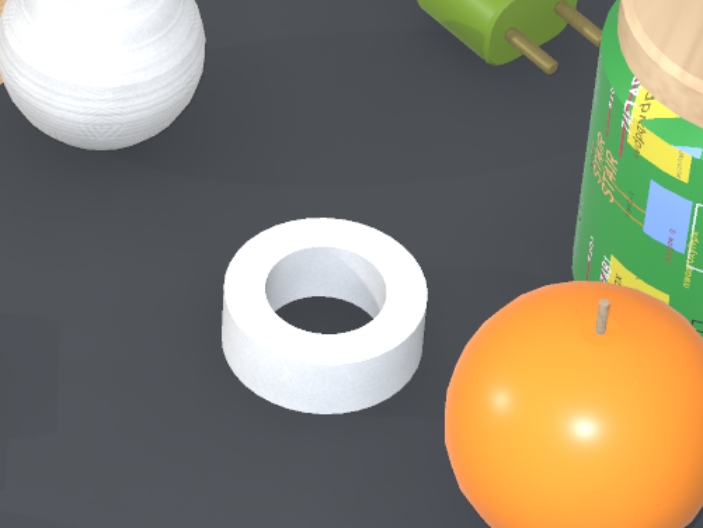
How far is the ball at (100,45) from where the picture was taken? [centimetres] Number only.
108.9

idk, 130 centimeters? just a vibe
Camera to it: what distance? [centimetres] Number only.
108.9

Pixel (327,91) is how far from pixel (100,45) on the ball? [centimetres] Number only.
8.7

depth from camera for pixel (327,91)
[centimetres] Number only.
115.2

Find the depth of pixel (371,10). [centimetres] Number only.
117.6

